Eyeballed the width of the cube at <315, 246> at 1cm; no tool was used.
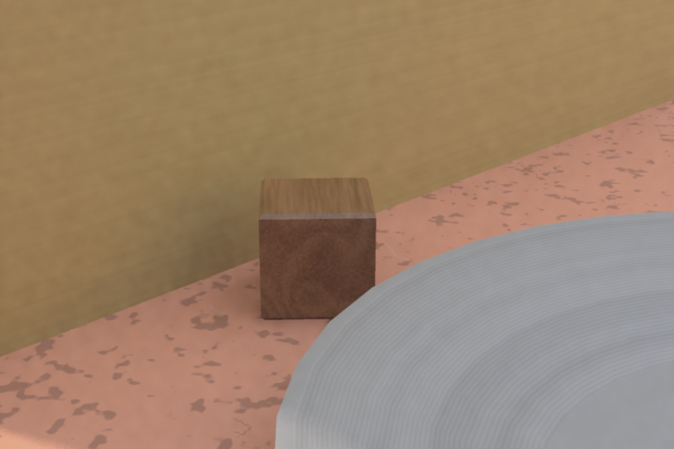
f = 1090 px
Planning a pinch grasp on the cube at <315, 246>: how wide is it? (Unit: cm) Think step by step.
Distance from the camera: about 27.9 cm
Opposite edges: (259, 249), (375, 248)
Apparent size = sqrt((375 - 259)^2 + (249 - 248)^2) = 116 px
Actual size = distance from the camera * apparent size / focal length = 27.9 * 116 / 1090 = 3.0 cm
